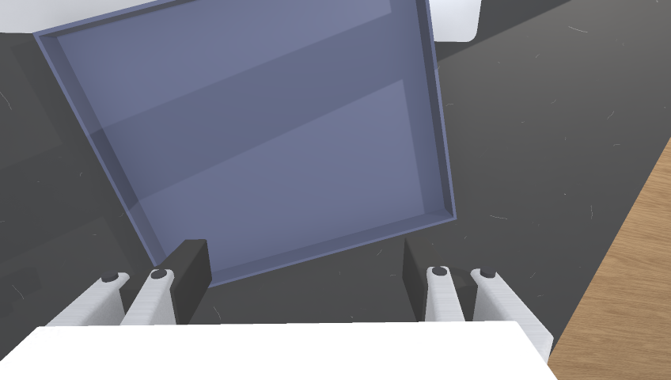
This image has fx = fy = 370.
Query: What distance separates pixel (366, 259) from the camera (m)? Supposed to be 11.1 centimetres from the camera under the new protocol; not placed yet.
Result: 0.42
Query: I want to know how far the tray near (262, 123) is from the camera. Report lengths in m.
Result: 0.345
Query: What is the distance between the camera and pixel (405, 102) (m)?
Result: 0.354
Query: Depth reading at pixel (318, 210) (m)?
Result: 0.385
